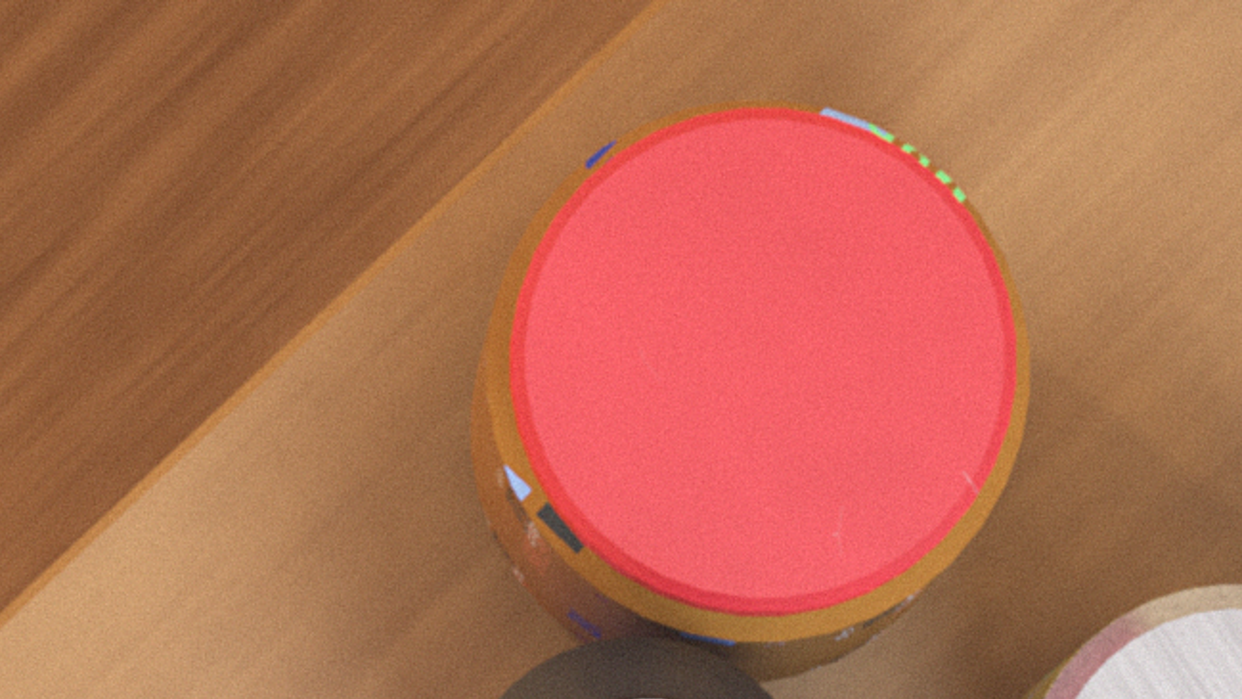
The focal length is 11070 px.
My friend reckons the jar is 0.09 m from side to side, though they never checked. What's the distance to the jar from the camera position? 1.67 m
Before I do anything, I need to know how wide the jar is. 0.08 m
